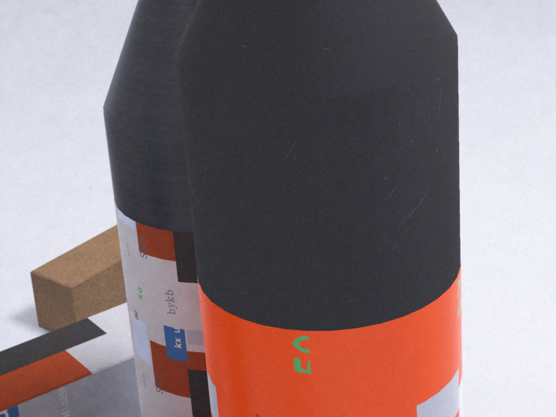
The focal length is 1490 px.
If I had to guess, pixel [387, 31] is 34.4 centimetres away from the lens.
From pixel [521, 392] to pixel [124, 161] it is 25.4 centimetres.
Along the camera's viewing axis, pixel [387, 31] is 42.9 centimetres out.
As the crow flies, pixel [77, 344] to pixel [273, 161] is 27.7 centimetres.
